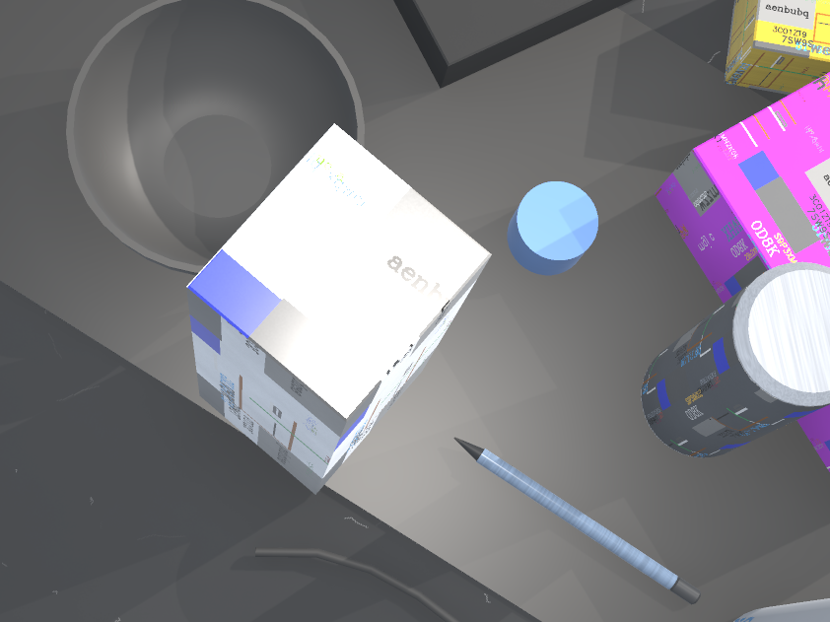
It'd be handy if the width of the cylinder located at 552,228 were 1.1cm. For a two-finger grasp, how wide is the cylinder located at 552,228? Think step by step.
Distance ≈ 65.8 cm
Edge pixels: (520, 203), (583, 253)
Size in pixels = sqrt((583 - 520)^2 + (253 - 203)^2) = 80 px
Focal length ≈ 1520 px
Actual size = distance * size in pixels / focal length = 65.8 * 80 / 1520 = 3.5 cm
